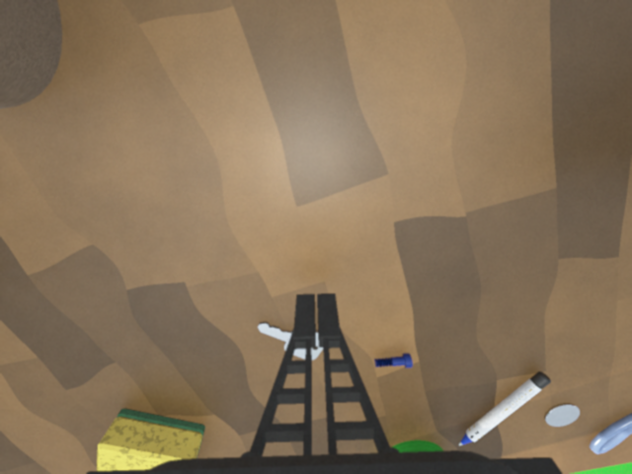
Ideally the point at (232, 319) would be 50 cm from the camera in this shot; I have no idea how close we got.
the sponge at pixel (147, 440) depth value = 21 cm
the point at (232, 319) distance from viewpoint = 19 cm
